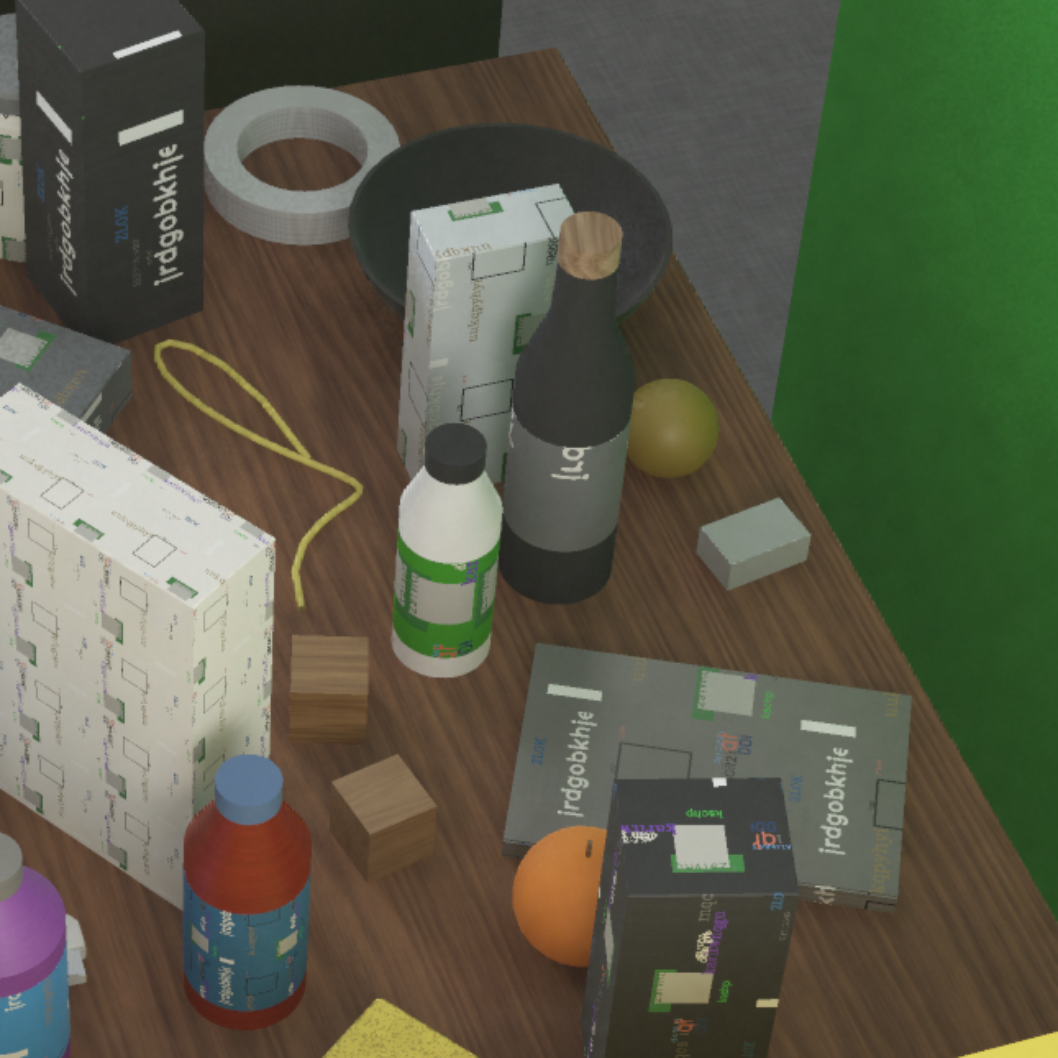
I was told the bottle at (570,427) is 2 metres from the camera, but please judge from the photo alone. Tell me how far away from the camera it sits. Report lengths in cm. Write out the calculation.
Real size ≈ 5.9 cm
Opposite edges: (511, 400), (630, 415)
Apparent size = sqrt((630 - 511)^2 + (415 - 400)^2) = 120 px
Focal length ≈ 3580 px
Distance from the camera = focal length * real size / apparent size = 3580 * 5.9 / 120 = 176.0 cm
